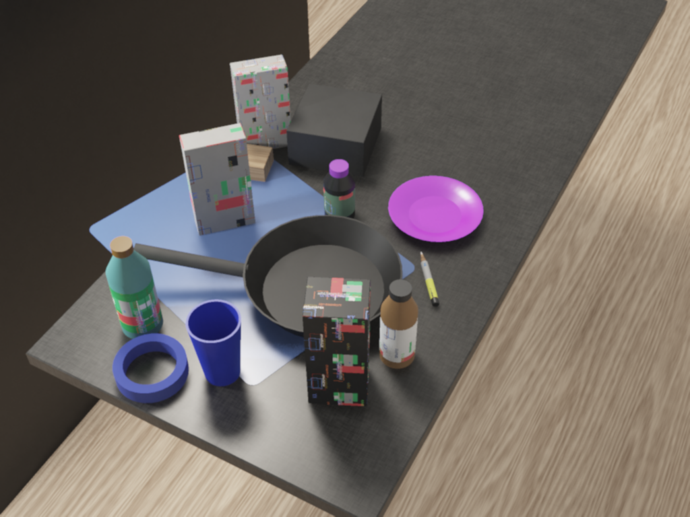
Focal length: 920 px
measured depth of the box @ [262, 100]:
1.56 meters
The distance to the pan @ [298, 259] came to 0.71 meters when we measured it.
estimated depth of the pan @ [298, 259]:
0.71 meters
